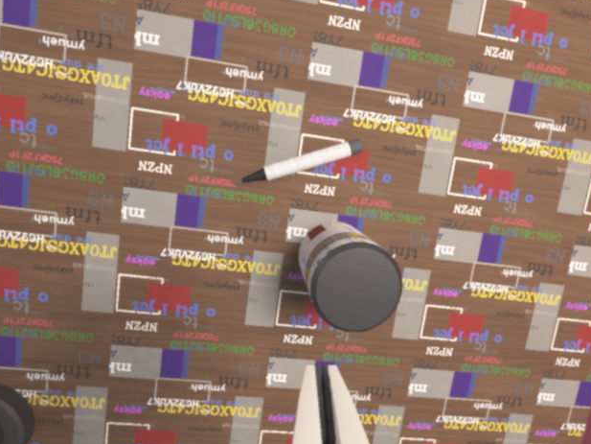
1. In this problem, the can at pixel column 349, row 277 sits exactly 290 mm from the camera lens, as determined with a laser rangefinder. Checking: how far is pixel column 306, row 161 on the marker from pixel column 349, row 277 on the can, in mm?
143 mm.
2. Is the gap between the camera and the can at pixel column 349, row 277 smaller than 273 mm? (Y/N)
N.
